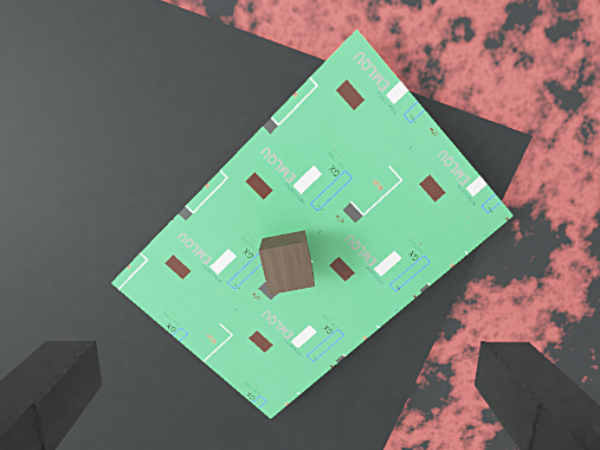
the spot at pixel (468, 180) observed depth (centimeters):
21.7
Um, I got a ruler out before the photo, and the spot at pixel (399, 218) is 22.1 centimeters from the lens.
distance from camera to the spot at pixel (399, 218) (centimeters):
22.1
